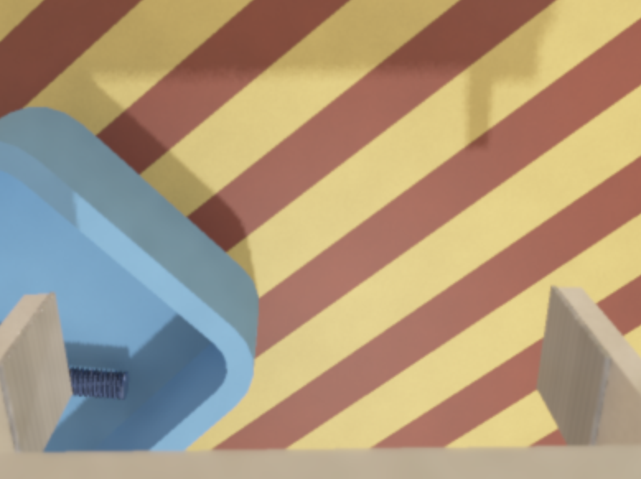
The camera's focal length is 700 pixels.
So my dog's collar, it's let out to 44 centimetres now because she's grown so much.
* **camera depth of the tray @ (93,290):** 19 centimetres
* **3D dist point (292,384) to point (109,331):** 5 centimetres
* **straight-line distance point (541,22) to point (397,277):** 7 centimetres
